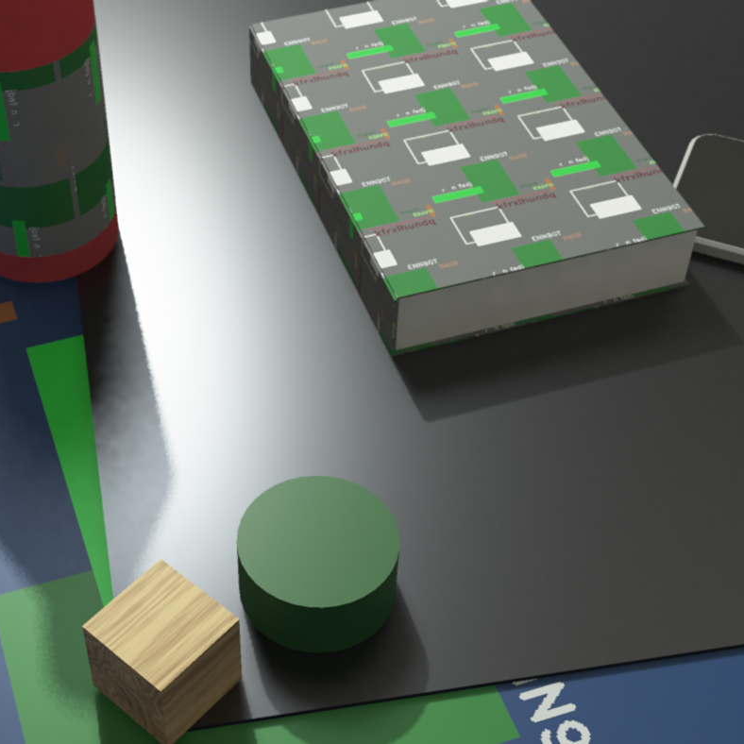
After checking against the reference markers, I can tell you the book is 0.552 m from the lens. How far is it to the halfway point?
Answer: It works out to 0.276 m.
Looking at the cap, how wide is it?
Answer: 0.047 m wide.
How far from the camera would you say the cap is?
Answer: 0.438 m.
